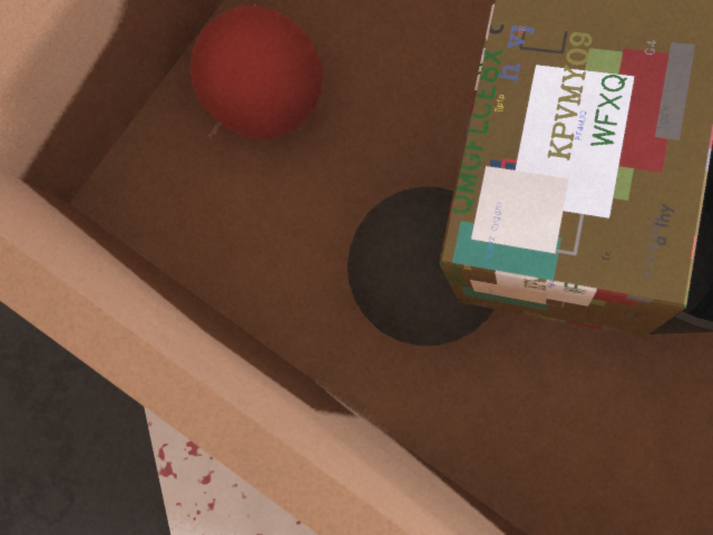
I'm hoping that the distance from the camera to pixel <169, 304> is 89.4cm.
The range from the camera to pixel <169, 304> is 27cm.
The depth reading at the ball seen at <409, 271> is 32.1cm.
